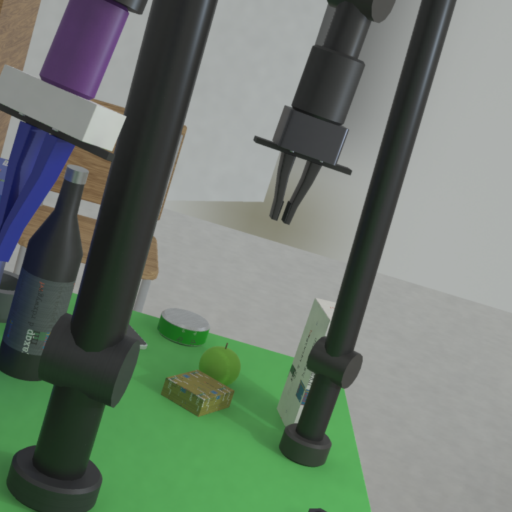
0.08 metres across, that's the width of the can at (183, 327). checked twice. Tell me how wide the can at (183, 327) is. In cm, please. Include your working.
True size = 8.0 cm (from the question)
No estimate is needed, so the answer is 8.0 cm.
